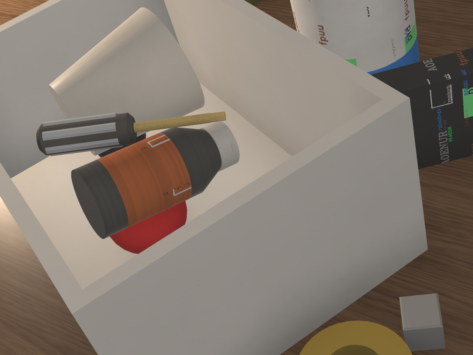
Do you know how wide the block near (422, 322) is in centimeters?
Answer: 2.1 cm
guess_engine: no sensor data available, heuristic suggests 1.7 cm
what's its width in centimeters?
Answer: 2.1 cm
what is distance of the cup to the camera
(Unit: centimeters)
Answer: 51.7 cm
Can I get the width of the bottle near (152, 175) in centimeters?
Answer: 4.4 cm
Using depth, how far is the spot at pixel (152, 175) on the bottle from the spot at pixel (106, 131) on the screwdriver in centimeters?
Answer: 5.3 cm
